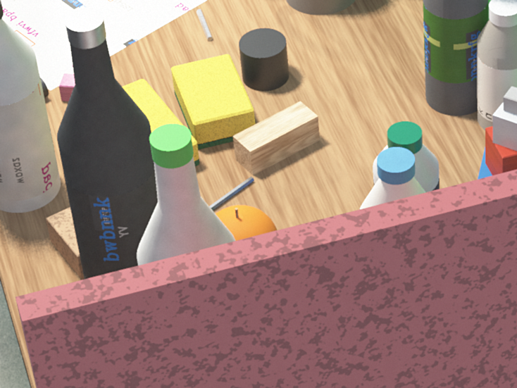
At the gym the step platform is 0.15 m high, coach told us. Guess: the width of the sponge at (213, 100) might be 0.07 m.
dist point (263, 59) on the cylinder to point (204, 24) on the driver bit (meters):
0.12
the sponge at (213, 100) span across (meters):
0.06
